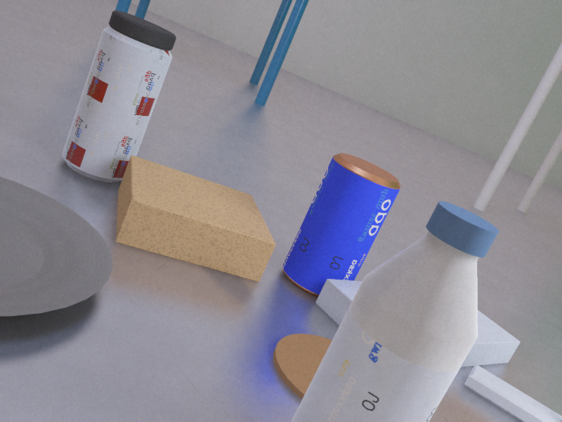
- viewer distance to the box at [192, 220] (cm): 49
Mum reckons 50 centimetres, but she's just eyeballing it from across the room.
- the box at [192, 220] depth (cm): 49
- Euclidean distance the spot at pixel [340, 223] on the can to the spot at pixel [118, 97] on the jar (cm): 23
